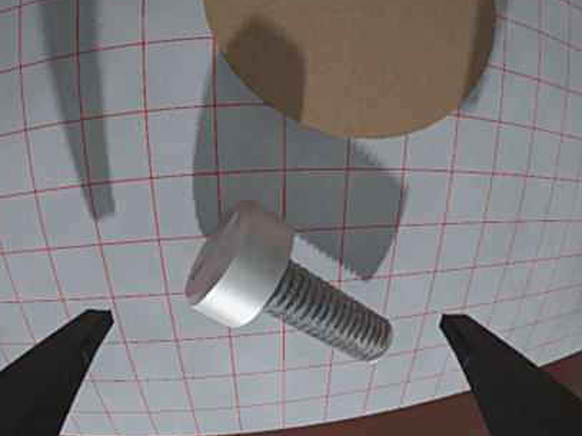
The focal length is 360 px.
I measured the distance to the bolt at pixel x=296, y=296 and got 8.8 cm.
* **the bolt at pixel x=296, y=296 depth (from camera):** 8.8 cm
